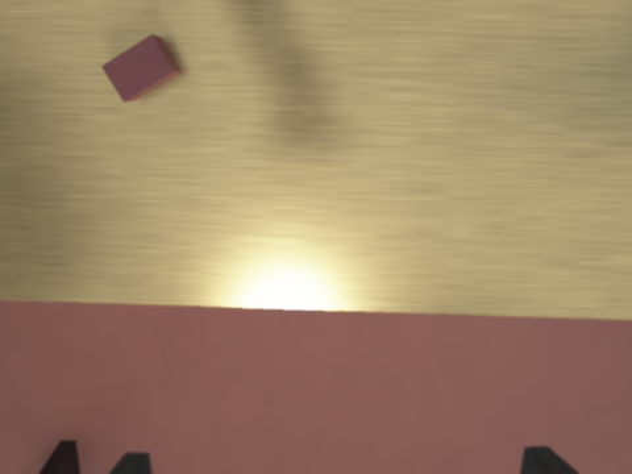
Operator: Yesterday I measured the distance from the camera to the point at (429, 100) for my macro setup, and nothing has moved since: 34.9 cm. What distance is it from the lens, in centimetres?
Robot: 34.9 cm
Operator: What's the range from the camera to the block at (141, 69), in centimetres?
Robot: 31.4 cm
